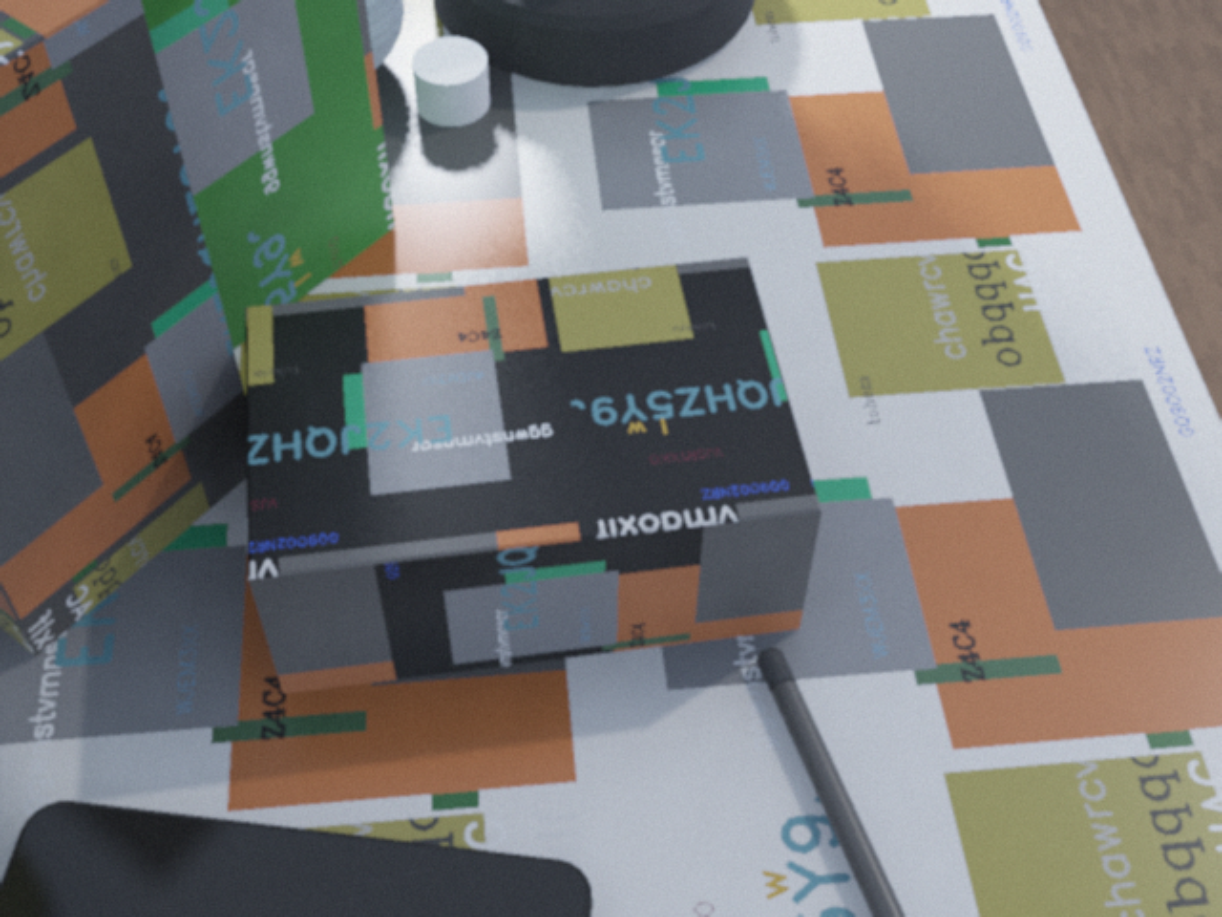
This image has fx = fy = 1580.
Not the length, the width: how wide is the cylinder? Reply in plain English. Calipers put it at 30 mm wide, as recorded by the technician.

For the cylinder, the width is 30 mm.

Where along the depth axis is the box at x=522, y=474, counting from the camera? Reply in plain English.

Measured from the camera, the box at x=522, y=474 is 470 mm away.

